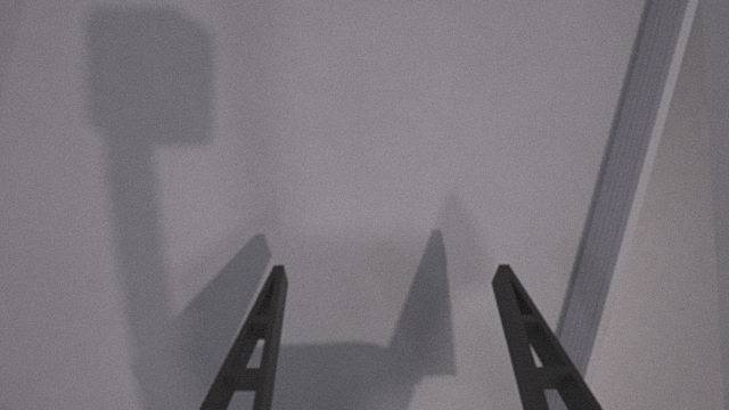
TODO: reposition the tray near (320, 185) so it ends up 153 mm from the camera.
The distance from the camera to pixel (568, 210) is 186 mm.
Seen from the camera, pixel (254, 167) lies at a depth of 171 mm.
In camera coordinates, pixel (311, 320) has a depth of 177 mm.
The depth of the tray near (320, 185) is 174 mm.
